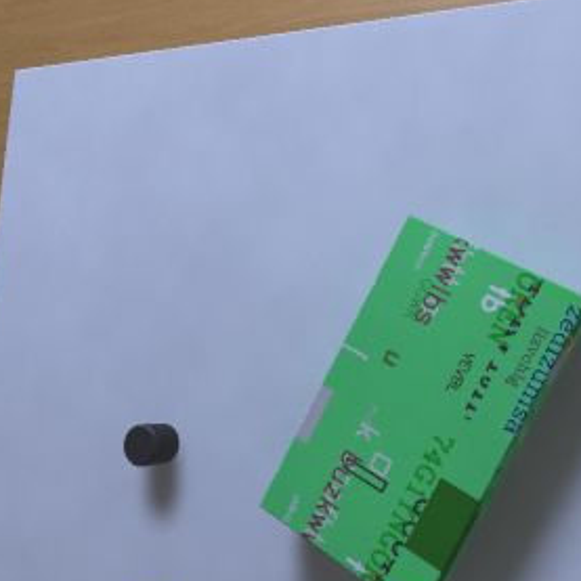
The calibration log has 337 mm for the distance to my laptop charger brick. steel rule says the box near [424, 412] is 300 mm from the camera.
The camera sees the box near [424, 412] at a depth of 300 mm.
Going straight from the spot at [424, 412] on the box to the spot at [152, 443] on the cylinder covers 164 mm.
